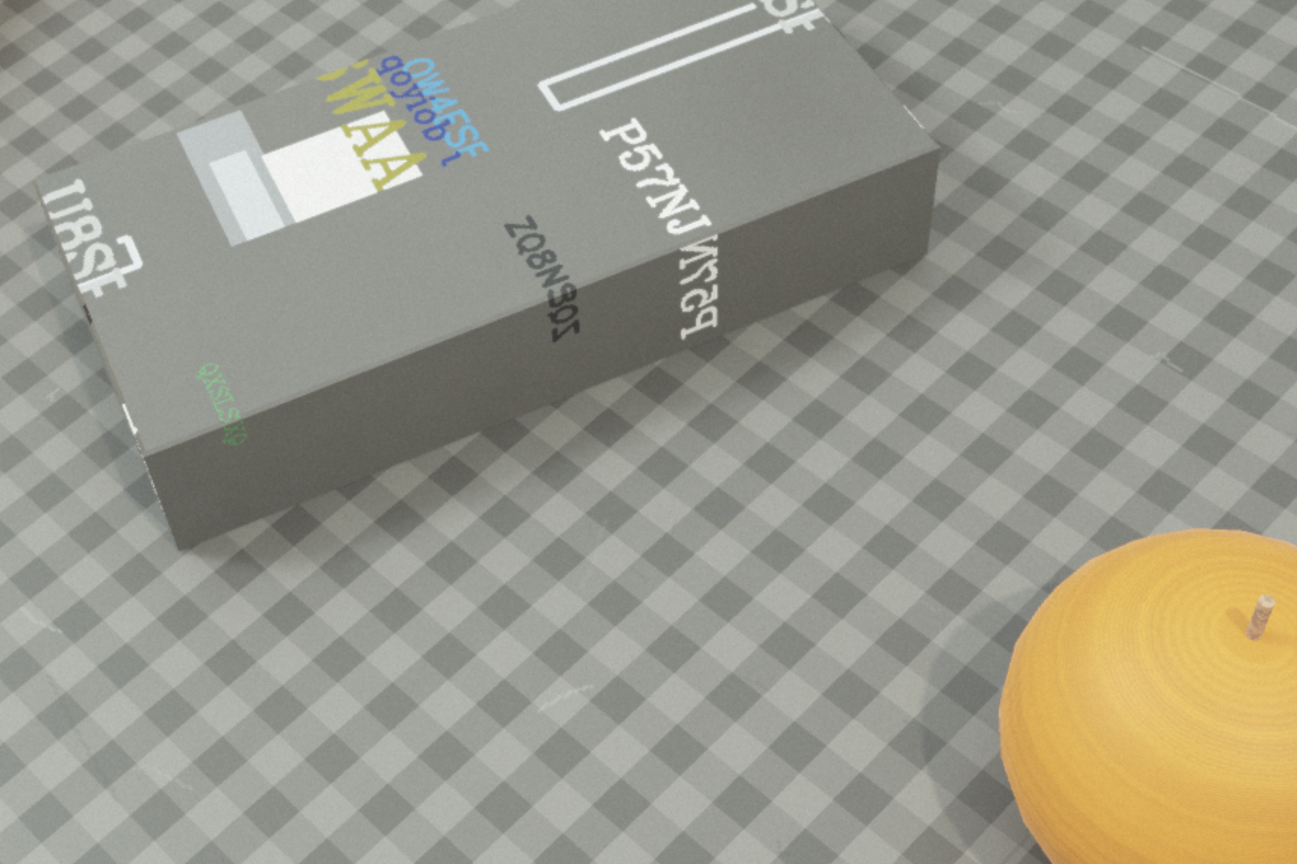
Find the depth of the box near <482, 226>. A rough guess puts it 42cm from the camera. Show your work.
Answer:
True size ≈ 18.8 cm
Endpoints: (105, 366), (866, 63)
Size in the image = √((866 − 105)² + (366 − 63)²) = 819 px
Focal length ≈ 1980 px
Distance = focal length × true size / size in the image = 1980 × 18.8 / 819 = 45.5 cm
